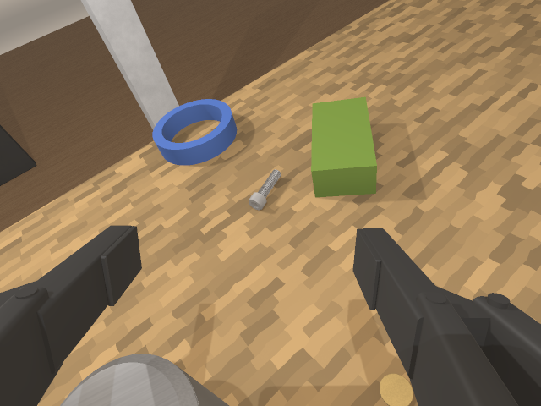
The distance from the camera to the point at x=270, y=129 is 41.1cm.
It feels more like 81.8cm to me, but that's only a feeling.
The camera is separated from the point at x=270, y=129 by 41.1cm.
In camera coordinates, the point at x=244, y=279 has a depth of 28.1cm.
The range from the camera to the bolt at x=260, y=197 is 32cm.
